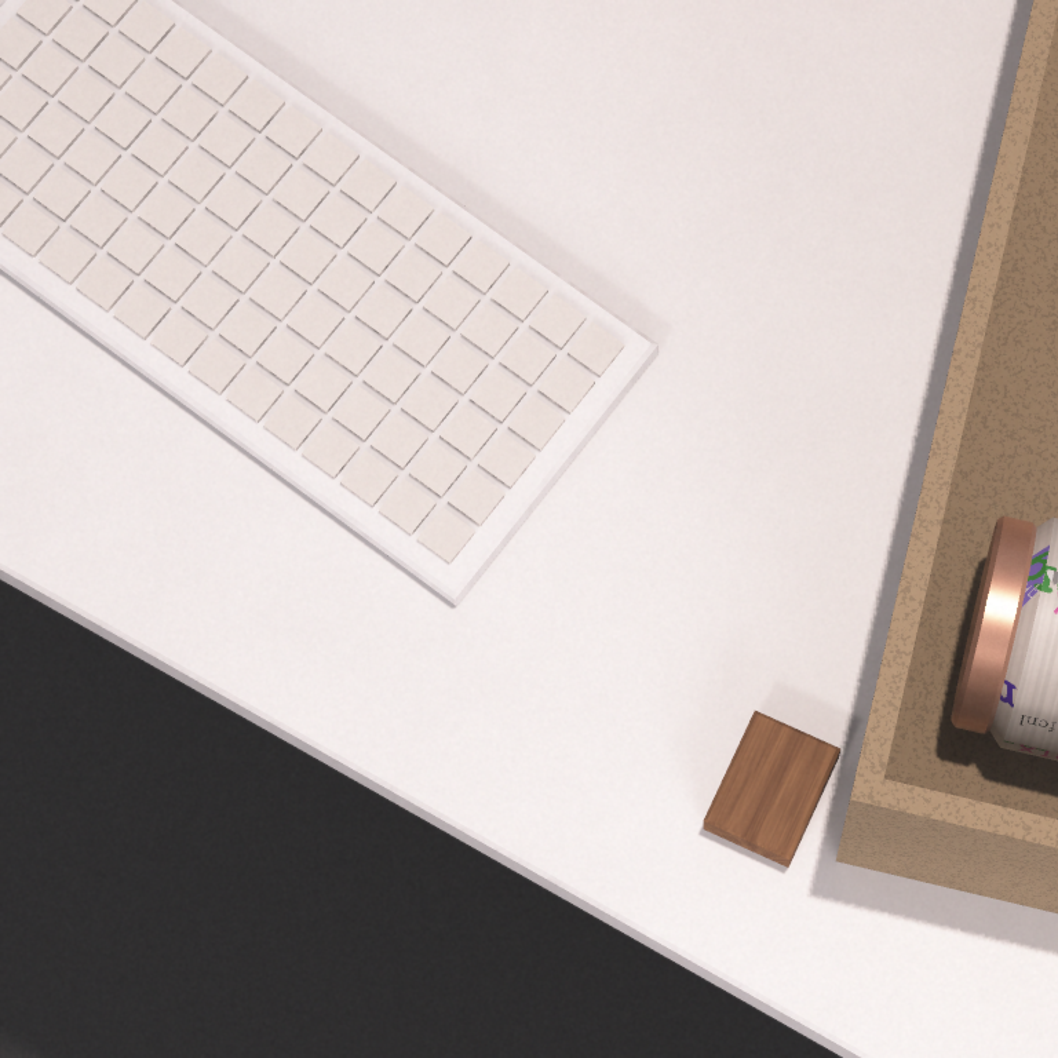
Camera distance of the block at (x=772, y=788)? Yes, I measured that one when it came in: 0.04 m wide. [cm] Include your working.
True size = 4.0 cm, as given
Edge pixels: (728, 769), (814, 808)
Apparent size = √((814 − 728)² + (808 − 769)²) = 94 px
Focal length ≈ 3320 px
Depth = focal length × true size ÷ apparent size = 3320 × 4.0 ÷ 94 = 141.3 cm
